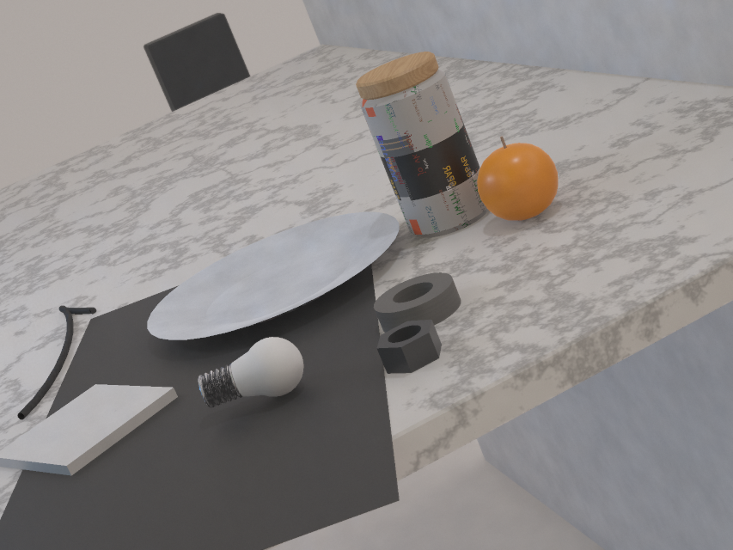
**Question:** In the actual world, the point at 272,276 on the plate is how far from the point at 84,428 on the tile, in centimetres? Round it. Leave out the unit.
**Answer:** 26

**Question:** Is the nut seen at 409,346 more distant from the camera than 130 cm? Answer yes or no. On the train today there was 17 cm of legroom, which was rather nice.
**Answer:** No

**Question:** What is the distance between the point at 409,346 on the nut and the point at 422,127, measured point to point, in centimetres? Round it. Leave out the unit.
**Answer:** 28

